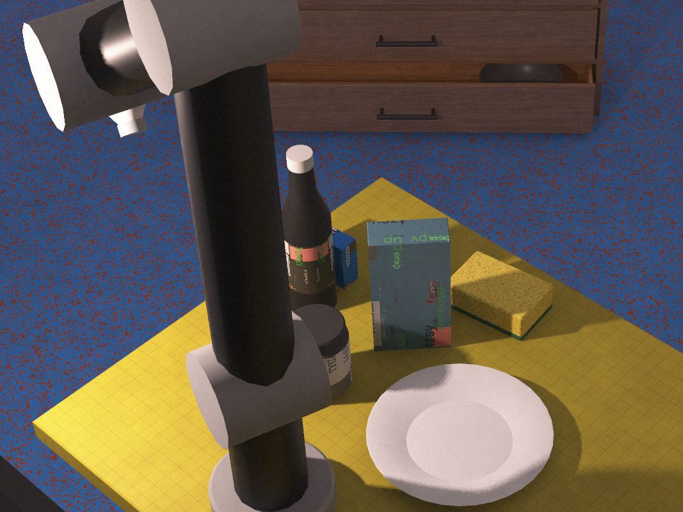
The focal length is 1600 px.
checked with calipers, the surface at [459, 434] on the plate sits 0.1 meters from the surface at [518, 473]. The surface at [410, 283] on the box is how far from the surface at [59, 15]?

0.62 meters.

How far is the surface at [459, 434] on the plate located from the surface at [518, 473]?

0.1 meters.

